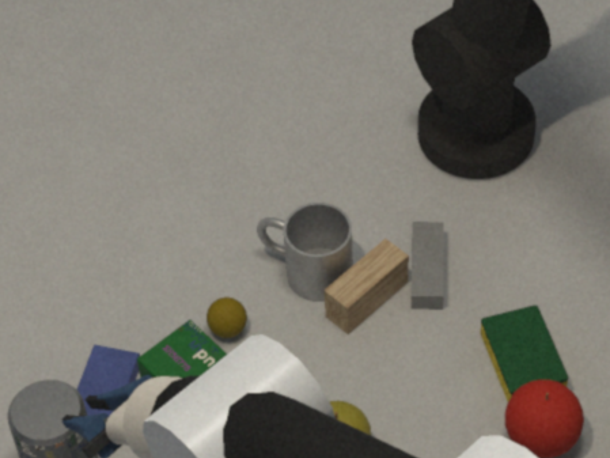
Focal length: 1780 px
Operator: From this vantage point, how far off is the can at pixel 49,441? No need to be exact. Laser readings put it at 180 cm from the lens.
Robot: 180 cm
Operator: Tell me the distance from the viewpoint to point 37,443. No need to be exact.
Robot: Approximately 180 cm
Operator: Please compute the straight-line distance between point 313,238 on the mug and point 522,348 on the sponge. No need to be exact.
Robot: Approximately 28 cm
